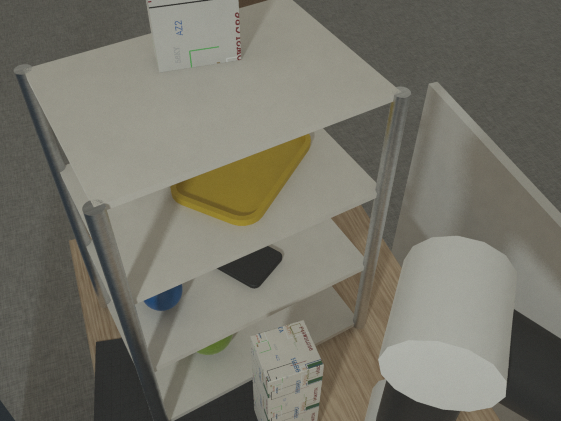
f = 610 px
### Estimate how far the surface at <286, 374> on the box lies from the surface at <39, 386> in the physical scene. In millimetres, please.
The direct distance between the surface at <286, 374> on the box and the surface at <39, 386> works out to 1210 millimetres.

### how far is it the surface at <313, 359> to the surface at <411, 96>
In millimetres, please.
Measured point to point, the surface at <313, 359> and the surface at <411, 96> are 2046 millimetres apart.

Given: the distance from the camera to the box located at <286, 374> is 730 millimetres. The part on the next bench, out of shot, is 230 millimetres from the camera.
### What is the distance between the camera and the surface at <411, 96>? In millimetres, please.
Relative to the camera, the surface at <411, 96> sits at a depth of 2601 millimetres.

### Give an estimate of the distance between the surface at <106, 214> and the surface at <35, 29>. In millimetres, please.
In the real scene, the surface at <106, 214> and the surface at <35, 29> are separated by 2731 millimetres, point to point.

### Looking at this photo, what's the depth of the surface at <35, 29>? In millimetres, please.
The camera depth at the surface at <35, 29> is 2941 millimetres.

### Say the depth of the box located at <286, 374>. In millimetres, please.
The distance from the camera to the box located at <286, 374> is 730 millimetres.

